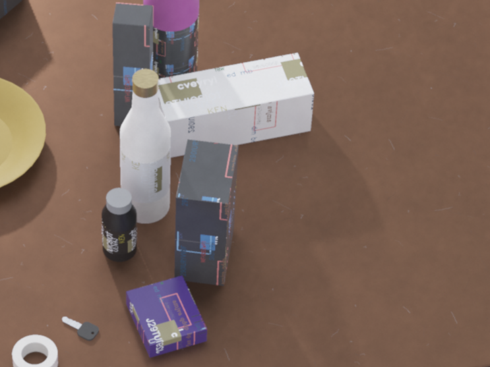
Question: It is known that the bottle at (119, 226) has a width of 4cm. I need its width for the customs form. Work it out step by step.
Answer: True size ≈ 4.0 cm (given)
So the width is 4.0 cm.
